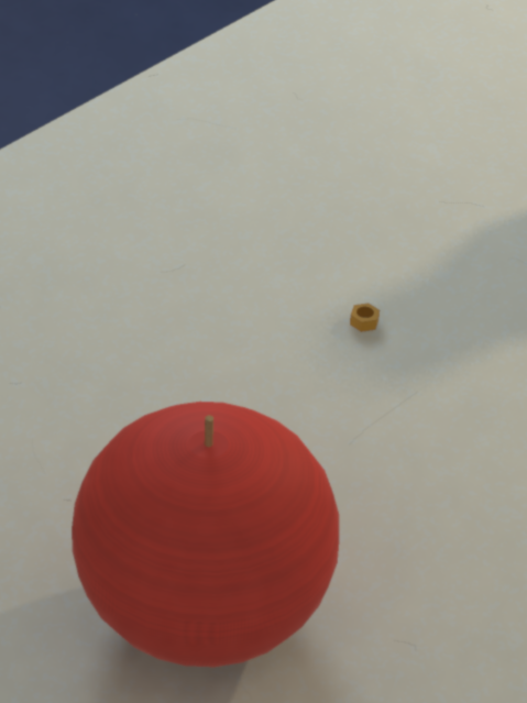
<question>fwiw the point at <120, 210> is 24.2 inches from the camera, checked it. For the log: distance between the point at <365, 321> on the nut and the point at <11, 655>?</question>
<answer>5.5 inches.</answer>
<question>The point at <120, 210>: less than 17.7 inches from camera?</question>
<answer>No.</answer>
